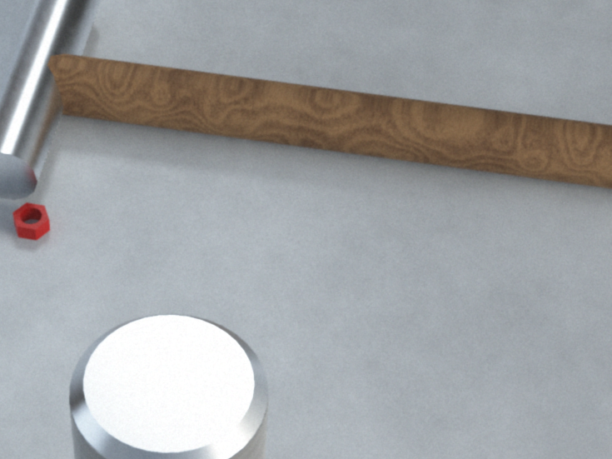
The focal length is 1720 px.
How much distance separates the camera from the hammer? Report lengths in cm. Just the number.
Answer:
68.5
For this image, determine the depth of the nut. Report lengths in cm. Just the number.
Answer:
67.4
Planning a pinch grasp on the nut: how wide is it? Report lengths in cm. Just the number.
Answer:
1.3
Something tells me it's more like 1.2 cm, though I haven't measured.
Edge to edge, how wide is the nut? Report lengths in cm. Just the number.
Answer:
1.3
